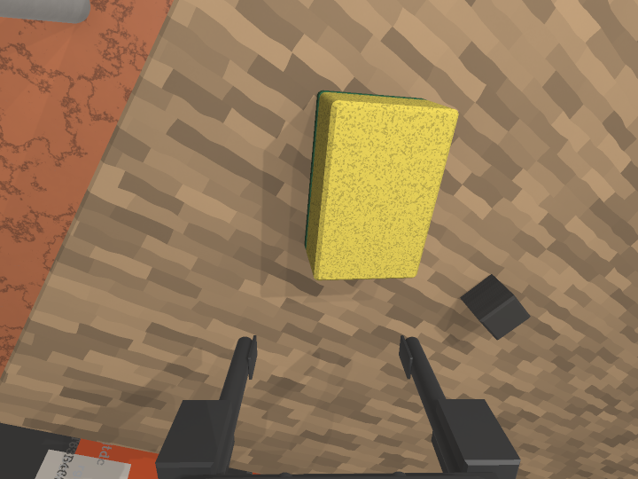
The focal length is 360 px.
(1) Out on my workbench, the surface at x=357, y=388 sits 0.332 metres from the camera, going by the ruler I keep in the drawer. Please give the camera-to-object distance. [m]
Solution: 0.332
